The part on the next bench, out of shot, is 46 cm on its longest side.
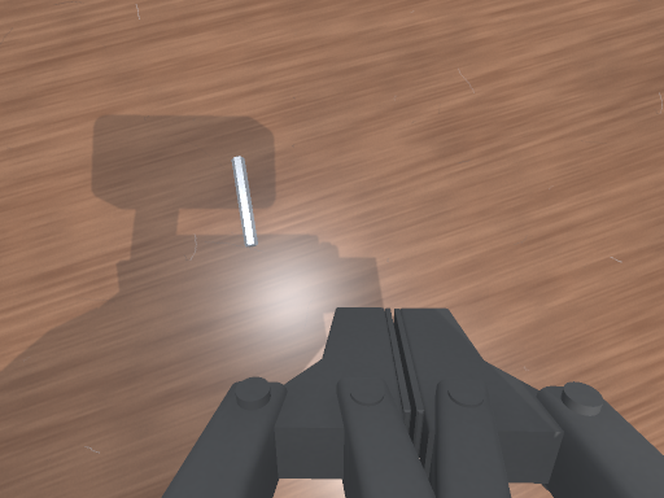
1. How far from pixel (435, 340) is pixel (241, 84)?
16 cm.
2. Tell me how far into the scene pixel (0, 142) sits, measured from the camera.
18 cm.
